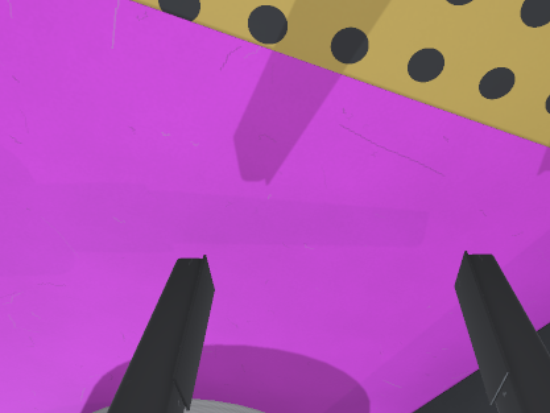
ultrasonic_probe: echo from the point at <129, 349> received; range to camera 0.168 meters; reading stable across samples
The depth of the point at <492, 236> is 0.119 meters.
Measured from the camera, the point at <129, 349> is 0.168 meters away.
